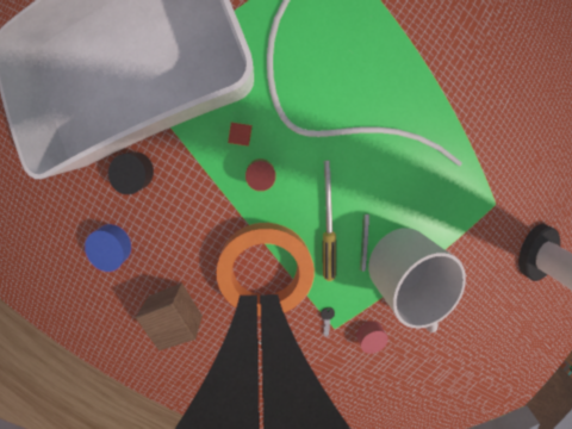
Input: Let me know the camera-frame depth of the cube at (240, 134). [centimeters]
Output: approximately 30.8 cm
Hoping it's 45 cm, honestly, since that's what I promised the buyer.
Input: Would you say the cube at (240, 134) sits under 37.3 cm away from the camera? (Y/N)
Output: Y
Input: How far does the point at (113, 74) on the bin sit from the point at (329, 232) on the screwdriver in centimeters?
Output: approximately 30.1 cm
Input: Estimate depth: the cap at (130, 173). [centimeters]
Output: approximately 30.3 cm
